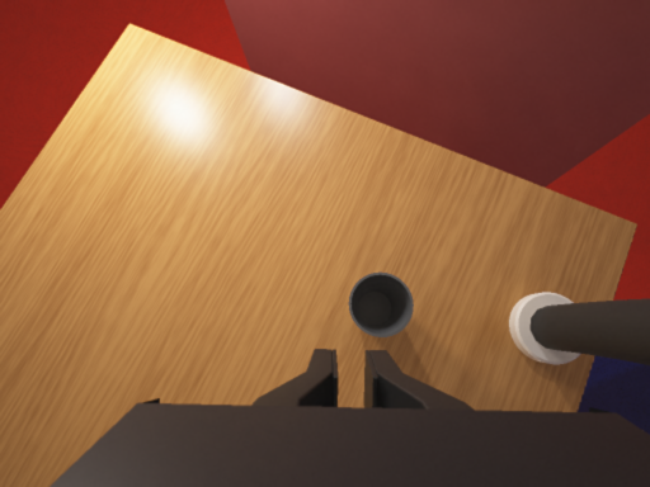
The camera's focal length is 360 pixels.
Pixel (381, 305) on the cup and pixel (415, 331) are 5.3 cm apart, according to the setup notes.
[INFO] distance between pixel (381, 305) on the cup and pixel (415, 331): 5.3 cm.
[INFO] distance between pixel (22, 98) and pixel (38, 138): 21.9 cm.
